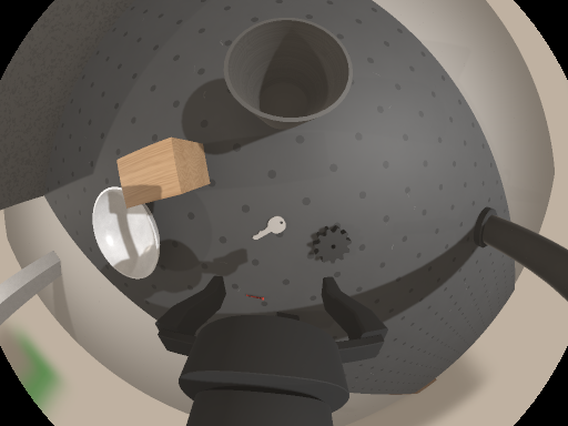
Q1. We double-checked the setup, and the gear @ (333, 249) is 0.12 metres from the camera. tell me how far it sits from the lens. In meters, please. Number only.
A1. 0.12

